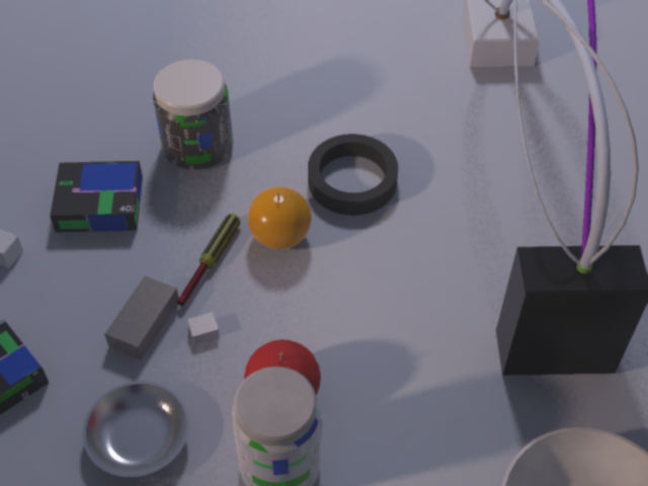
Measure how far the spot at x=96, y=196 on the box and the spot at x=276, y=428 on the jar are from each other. 399mm
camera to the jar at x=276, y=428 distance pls 816mm
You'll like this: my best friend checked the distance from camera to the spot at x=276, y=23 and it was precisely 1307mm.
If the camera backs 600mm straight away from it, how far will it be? 1907mm
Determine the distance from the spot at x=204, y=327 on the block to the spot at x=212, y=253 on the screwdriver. 91mm
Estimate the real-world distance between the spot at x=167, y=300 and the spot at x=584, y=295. 410mm
